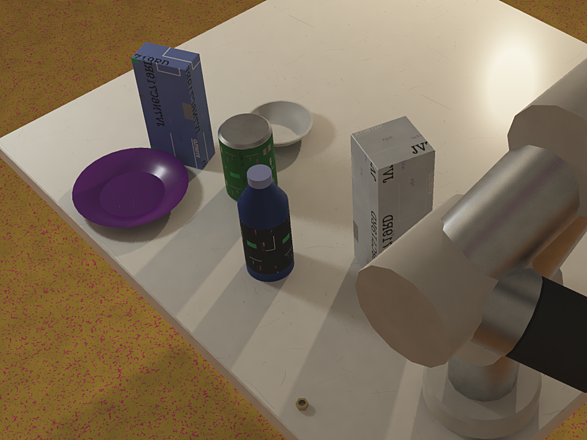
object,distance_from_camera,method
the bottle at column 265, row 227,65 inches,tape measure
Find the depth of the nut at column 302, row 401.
The camera is 61.4 inches from the nut at column 302, row 401.

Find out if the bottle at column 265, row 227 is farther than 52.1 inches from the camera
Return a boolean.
True

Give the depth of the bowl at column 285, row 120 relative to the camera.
The camera is 81 inches from the bowl at column 285, row 120.

